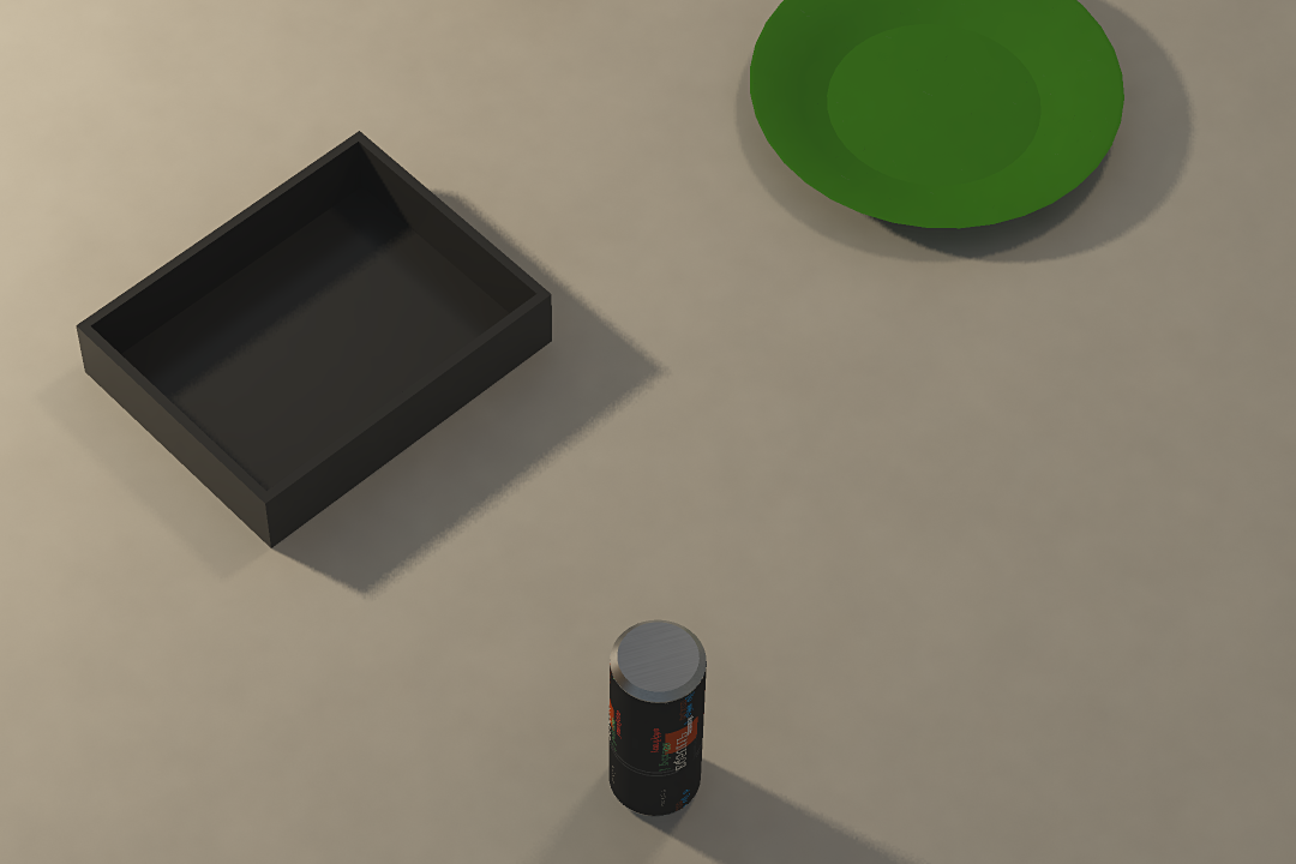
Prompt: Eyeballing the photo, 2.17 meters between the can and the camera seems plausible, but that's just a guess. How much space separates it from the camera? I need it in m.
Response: About 1.91 meters.

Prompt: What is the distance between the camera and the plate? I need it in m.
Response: About 2.31 meters.

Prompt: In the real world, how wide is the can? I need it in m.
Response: About 0.05 meters.

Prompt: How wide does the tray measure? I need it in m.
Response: About 0.24 meters.

